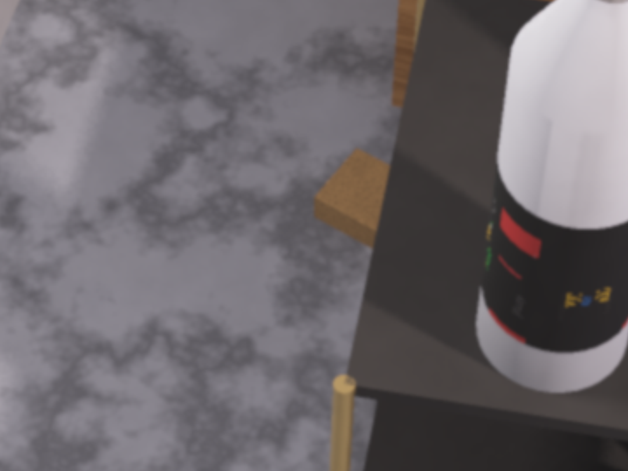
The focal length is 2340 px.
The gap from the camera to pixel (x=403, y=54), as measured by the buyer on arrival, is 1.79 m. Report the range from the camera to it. 1.79 m
